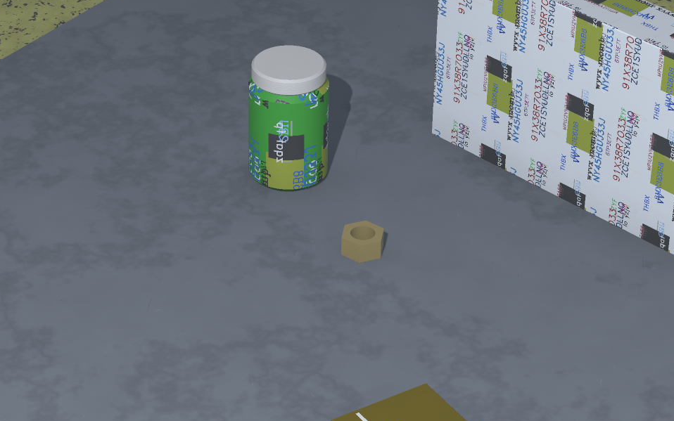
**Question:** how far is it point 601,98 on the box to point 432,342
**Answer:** 0.25 m

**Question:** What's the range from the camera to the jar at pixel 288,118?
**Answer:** 1.85 m

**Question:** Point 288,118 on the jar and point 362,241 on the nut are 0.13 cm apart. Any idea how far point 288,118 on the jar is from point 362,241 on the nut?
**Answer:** 0.13 cm can't be right. It looks like about 0.13 m.

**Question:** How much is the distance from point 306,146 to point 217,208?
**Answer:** 0.09 m

